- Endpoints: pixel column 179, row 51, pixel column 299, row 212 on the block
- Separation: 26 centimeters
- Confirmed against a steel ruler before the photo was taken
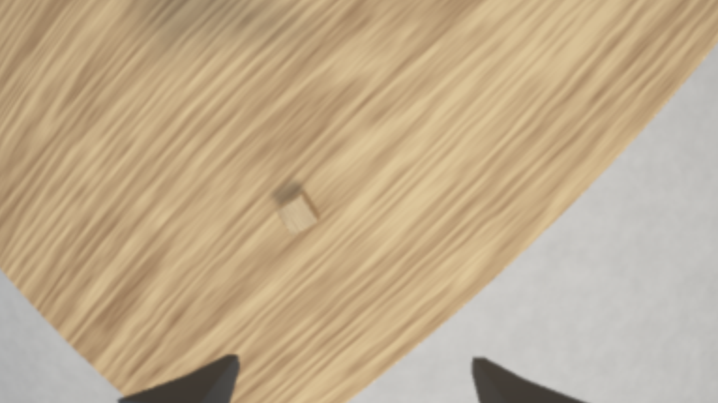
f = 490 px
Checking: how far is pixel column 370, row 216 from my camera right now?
62.9 centimeters.
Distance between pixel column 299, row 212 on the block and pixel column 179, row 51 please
26 centimeters.
